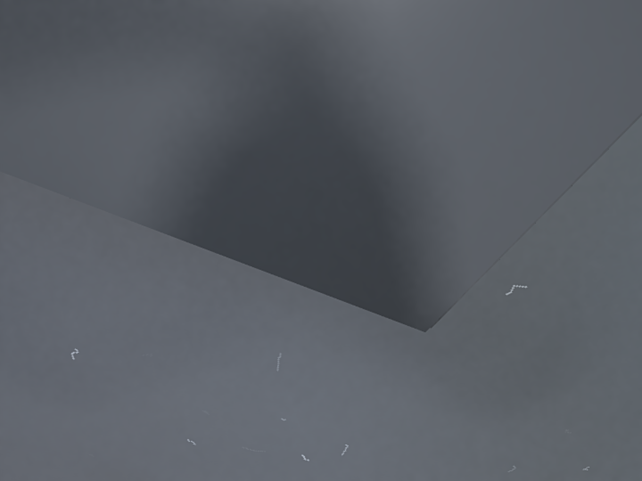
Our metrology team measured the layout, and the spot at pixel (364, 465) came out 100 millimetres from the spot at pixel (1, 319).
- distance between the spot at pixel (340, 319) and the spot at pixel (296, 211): 58 millimetres.
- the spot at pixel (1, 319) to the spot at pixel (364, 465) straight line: 100 millimetres.
